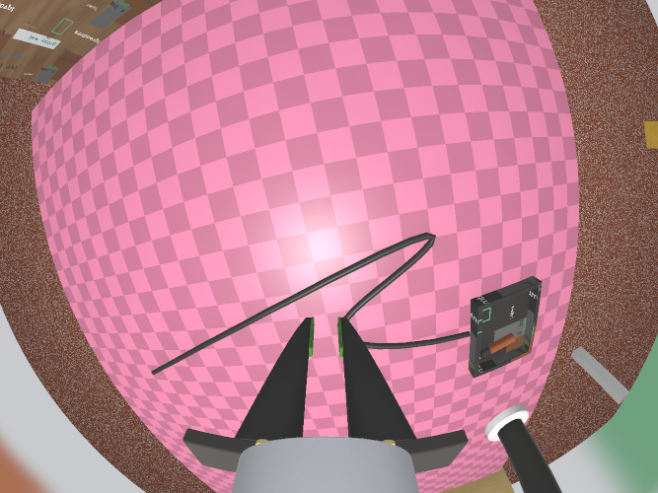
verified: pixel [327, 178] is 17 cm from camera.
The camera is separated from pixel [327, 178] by 17 cm.
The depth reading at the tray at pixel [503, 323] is 20 cm.
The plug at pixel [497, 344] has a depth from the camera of 19.8 cm.
